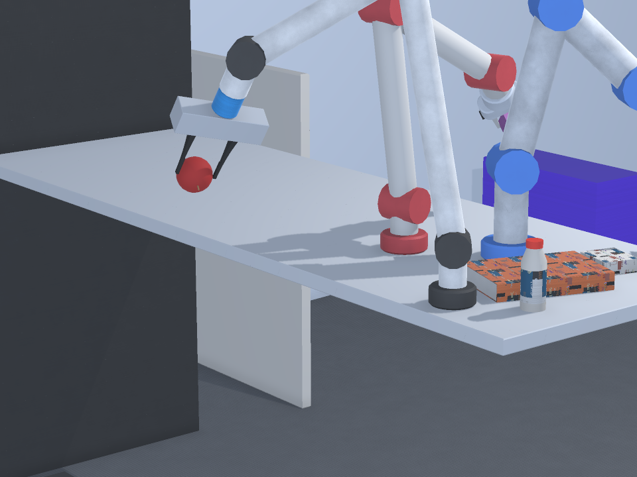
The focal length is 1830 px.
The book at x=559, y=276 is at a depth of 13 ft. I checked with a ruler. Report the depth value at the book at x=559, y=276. 13 ft.
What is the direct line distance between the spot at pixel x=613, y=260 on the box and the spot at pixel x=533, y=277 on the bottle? ~1.2 ft.
